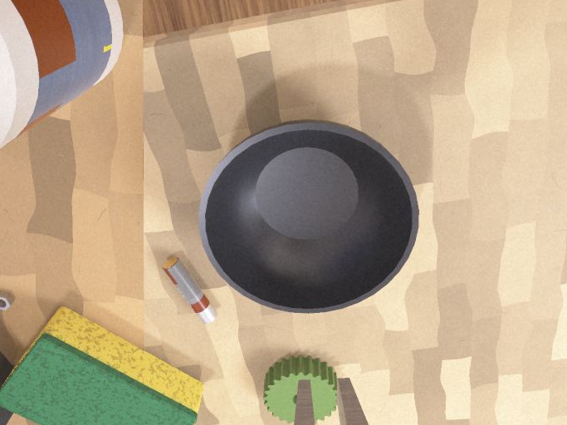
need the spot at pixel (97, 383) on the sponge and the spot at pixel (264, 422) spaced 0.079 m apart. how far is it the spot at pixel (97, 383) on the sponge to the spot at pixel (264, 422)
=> roughly 0.122 m
